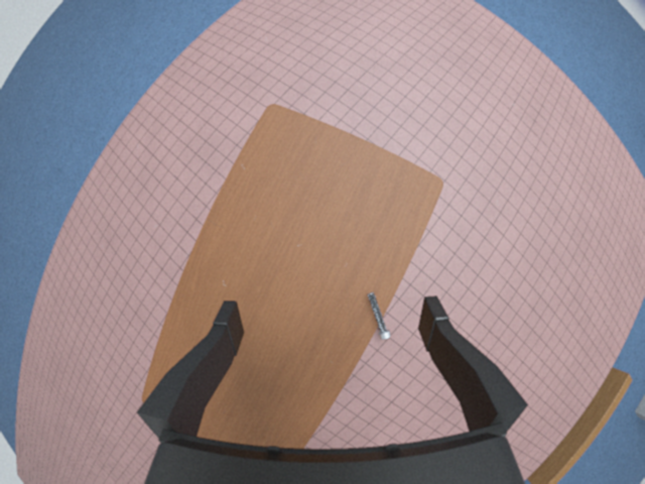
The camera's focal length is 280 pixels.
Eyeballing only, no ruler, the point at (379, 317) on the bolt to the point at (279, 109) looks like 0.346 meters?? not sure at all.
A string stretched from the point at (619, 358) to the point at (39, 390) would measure 2.58 meters.
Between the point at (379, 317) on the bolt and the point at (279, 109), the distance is 0.259 meters.
